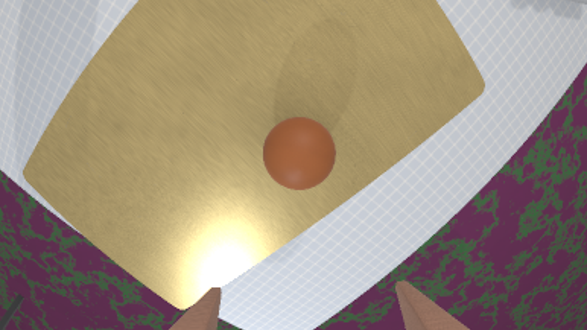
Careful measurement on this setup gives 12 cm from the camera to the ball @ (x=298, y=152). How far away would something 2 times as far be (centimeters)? 24 cm
